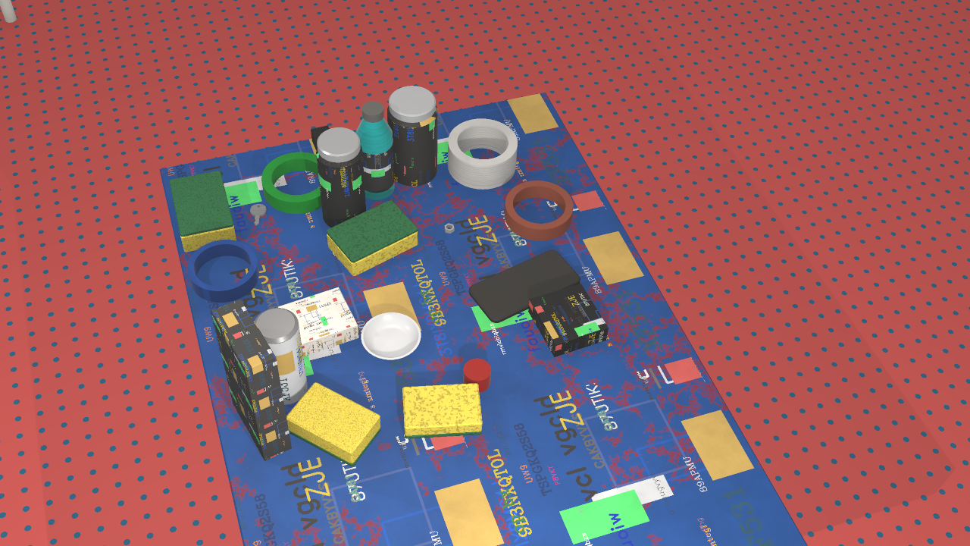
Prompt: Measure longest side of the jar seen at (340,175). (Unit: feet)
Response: 0.4 ft

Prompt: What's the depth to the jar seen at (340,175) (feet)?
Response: 4.9 ft

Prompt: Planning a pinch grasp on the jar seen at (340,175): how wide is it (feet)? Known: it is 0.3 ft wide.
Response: 0.3 ft

